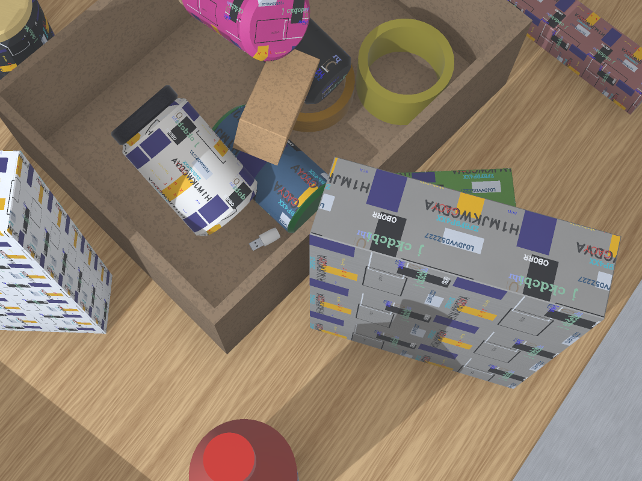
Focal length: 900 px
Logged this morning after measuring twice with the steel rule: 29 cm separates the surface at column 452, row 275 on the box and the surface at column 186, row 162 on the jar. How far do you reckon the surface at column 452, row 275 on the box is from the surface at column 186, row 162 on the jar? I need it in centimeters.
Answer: 29
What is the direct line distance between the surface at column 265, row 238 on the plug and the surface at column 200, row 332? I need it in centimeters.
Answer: 10.8
